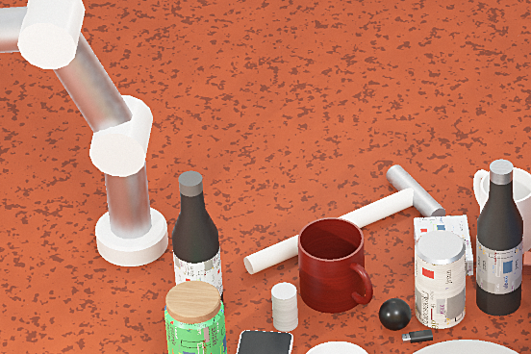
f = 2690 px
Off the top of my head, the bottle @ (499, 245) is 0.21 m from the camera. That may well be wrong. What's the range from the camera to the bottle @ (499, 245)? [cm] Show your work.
Real span: about 5.8 cm
Opposite edges: (477, 237), (523, 238)
Span in the image = sqrt((523 - 477)^2 + (238 - 237)^2) = 46 px
Depth = focal length * real span / span in the image = 2690 * 5.8 / 46 = 339.2 cm
